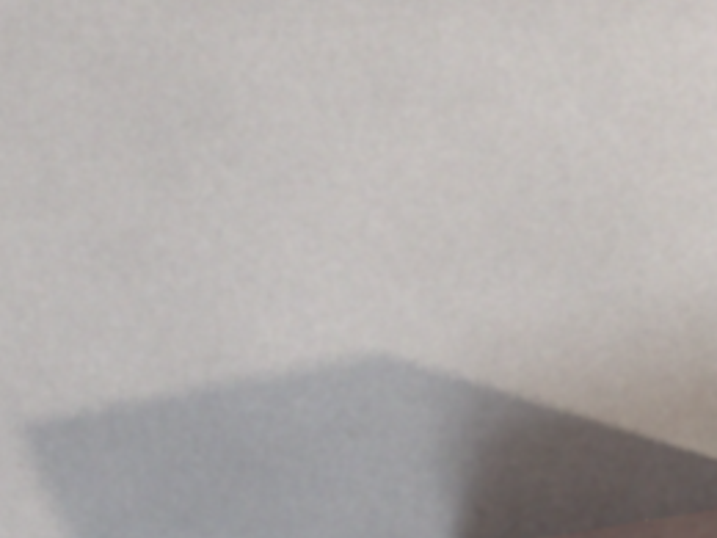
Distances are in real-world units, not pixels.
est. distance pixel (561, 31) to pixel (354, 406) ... 0.075 meters
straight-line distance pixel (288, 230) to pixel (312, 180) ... 0.01 meters
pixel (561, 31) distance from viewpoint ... 0.205 meters
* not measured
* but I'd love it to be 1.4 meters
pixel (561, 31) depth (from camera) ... 0.205 meters
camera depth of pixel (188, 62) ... 0.213 meters
